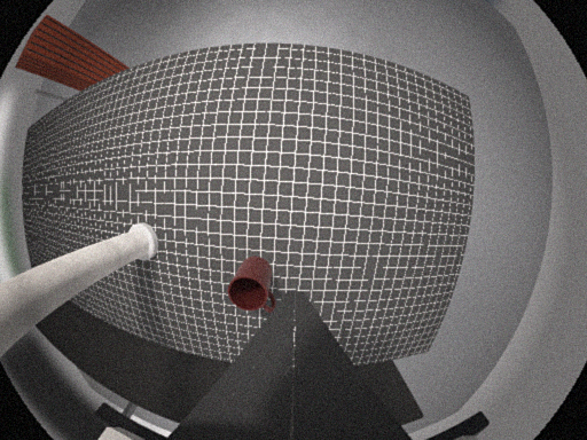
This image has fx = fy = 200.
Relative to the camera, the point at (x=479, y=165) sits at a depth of 124.4 cm.
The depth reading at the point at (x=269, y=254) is 40.9 cm.
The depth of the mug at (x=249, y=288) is 39.5 cm.
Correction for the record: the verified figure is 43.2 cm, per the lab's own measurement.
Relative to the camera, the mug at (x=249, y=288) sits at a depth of 43.2 cm.
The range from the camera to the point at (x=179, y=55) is 36.2 cm.
